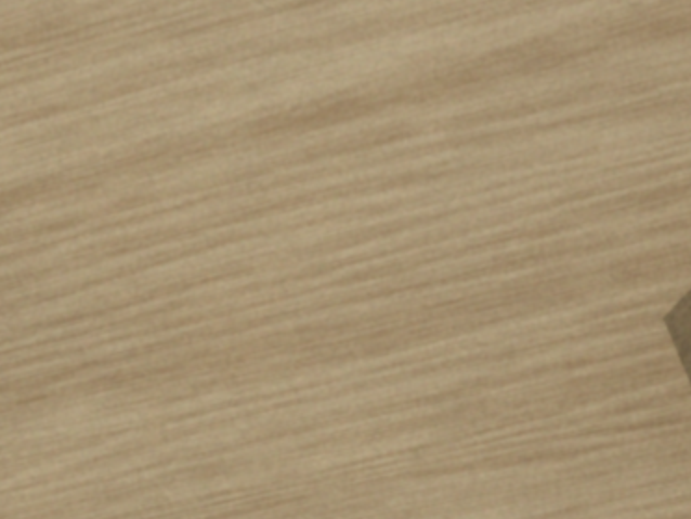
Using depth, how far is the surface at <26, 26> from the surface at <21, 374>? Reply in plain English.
A string stretched from the surface at <26, 26> to the surface at <21, 374> would measure 3.4 inches.
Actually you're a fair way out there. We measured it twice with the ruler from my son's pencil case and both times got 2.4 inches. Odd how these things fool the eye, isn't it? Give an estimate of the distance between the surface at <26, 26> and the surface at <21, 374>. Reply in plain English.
A straight line from the surface at <26, 26> to the surface at <21, 374> would be 2.4 inches long.
